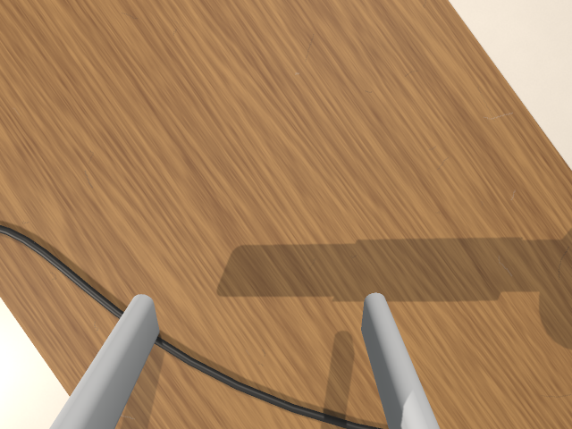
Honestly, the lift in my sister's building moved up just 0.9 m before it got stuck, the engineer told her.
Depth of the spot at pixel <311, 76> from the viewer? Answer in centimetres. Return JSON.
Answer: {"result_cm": 15.6}
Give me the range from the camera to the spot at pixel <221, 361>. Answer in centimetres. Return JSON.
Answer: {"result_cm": 15.1}
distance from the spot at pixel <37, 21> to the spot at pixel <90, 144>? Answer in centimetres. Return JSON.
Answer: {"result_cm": 6.1}
